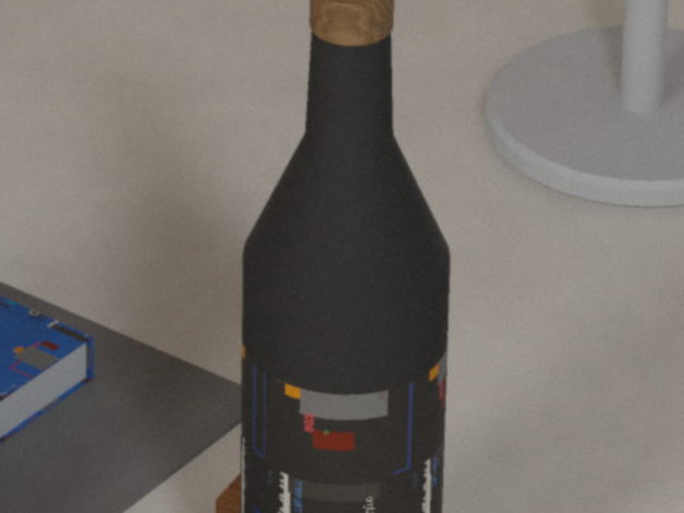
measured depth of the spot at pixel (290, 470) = 1.99 meters
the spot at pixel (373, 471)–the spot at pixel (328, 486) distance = 0.02 meters
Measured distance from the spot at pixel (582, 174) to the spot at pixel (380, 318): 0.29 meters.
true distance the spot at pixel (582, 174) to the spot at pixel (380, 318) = 0.29 meters
